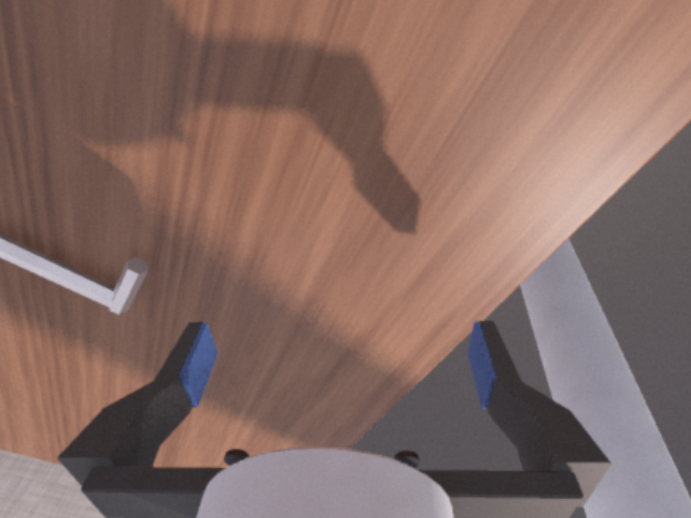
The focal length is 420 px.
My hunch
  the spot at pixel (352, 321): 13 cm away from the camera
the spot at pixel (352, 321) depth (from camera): 19 cm
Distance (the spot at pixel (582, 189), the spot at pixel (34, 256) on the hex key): 21 cm
